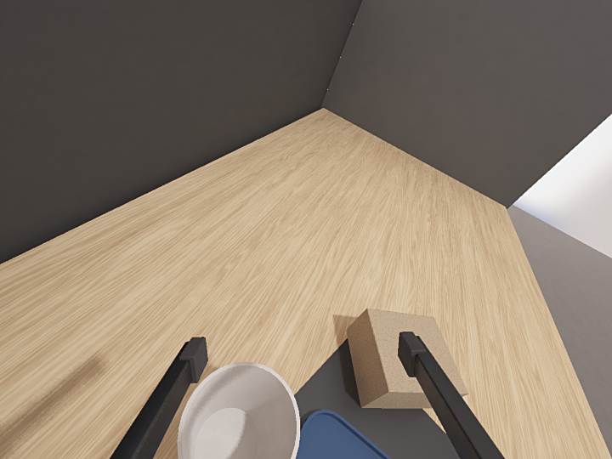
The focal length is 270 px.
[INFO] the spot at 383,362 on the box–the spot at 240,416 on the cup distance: 0.156 metres
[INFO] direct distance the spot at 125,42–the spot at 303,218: 0.352 metres
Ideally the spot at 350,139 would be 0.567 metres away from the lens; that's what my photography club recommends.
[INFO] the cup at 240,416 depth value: 0.263 metres
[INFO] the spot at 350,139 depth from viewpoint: 0.933 metres
